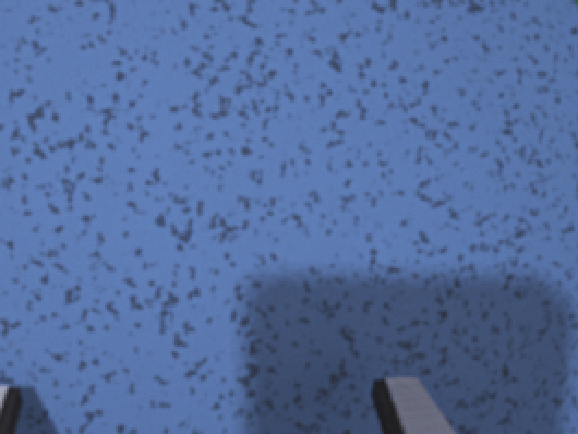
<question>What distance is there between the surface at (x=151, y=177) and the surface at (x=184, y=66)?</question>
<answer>22 millimeters</answer>
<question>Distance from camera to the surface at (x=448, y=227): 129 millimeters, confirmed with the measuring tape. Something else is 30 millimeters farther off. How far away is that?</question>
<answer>159 millimeters</answer>
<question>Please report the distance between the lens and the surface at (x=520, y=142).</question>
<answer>133 millimeters</answer>
